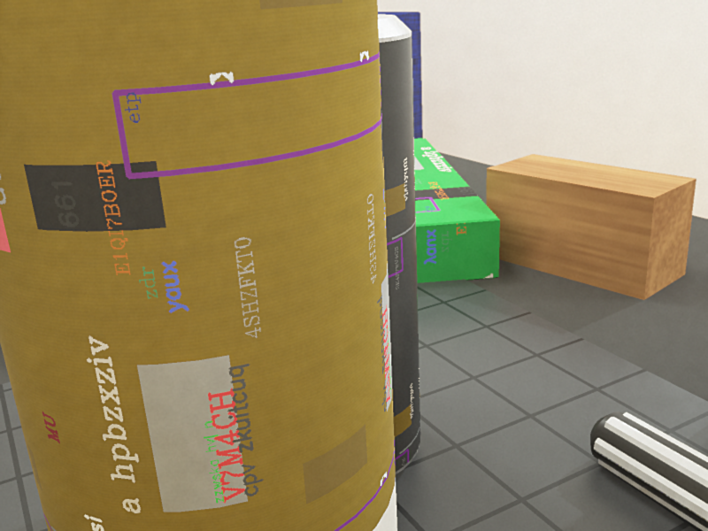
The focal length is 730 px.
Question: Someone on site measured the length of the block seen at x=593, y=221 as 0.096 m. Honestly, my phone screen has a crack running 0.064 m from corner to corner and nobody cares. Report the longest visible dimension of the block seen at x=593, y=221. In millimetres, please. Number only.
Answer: 96

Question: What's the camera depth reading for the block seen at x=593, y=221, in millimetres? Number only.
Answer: 346

